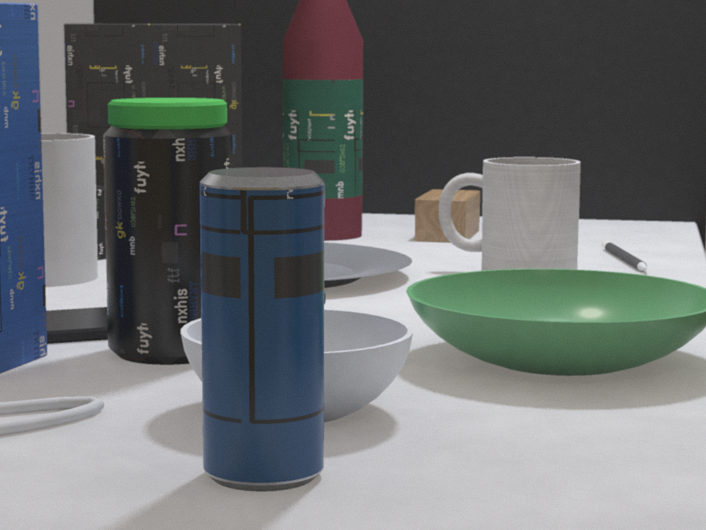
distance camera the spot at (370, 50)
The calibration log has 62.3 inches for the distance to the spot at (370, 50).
62.3 inches

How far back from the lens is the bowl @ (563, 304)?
about 37.8 inches

